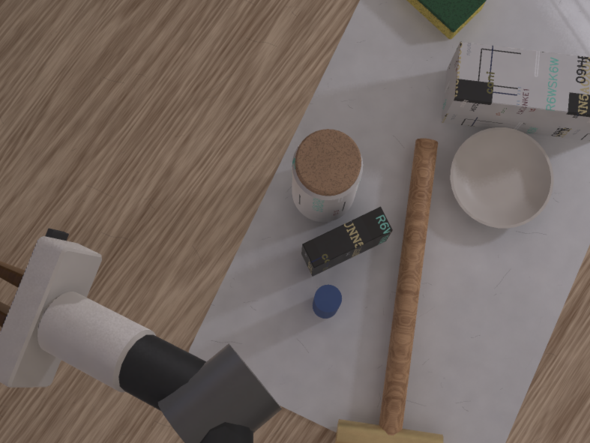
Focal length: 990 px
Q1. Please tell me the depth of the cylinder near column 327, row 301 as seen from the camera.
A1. 39.1 inches.

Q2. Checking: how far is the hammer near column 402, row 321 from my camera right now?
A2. 41.2 inches.

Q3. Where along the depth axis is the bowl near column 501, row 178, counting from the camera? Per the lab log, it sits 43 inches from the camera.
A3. 43 inches.

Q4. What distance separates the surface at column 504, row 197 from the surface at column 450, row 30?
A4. 7.7 inches.

